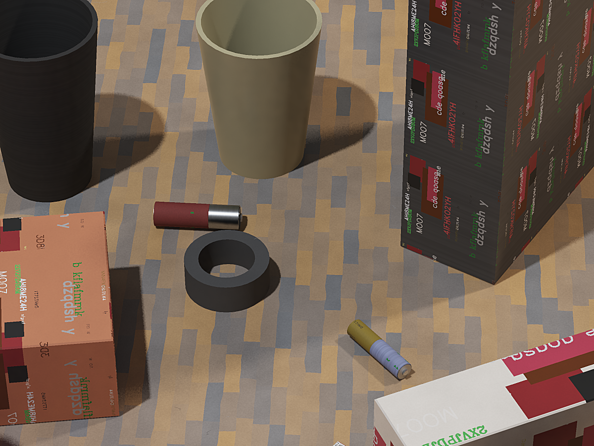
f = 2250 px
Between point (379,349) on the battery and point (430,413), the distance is 8.3 cm.
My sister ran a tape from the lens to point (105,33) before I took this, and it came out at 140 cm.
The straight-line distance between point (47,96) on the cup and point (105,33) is 18.7 cm.
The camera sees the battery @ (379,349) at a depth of 117.6 cm.
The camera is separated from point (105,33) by 140 cm.
